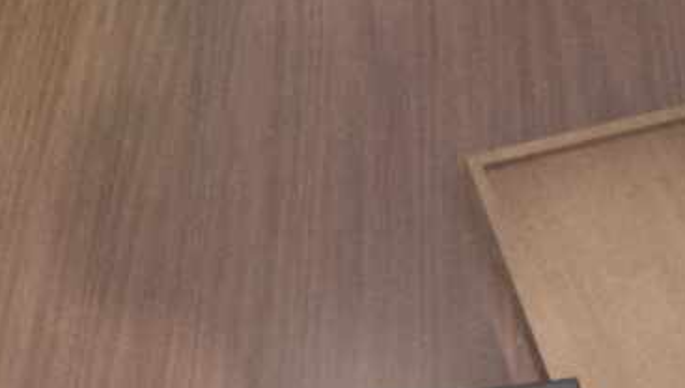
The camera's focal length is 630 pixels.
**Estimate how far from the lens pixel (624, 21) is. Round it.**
The depth is 24 centimeters.

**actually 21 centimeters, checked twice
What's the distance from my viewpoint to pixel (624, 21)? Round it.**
21 centimeters from the camera.

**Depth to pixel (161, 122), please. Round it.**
It's 20 centimeters away.

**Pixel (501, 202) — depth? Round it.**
That's 19 centimeters.

